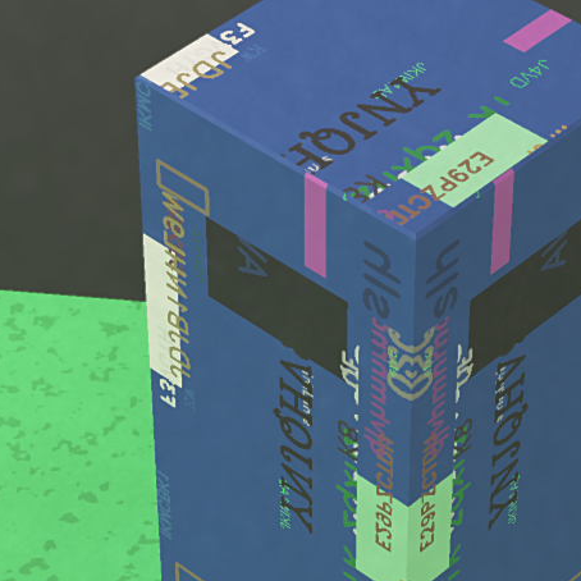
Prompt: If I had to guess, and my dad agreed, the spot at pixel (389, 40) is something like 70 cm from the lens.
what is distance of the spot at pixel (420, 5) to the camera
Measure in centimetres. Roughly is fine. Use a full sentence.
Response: The scene depth at the spot at pixel (420, 5) is 56 cm.

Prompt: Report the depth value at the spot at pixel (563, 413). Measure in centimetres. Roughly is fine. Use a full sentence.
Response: The range from the camera to the spot at pixel (563, 413) is 59 cm.

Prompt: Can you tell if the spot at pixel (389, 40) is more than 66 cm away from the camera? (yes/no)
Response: No.

